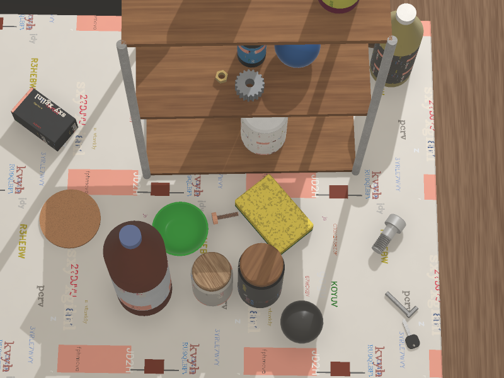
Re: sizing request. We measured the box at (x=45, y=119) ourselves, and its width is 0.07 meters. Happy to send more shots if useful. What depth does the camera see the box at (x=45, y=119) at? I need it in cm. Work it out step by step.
Actual size ≈ 7.0 cm (given)
Opposite edges: (33, 133), (55, 104)
Size in pixels = √((55 - 33)² + (133 - 104)²) = 36 px
Focal length ≈ 1320 px
Distance = focal length × actual size / size in pixels = 1320 × 7.0 / 36 = 256.7 cm
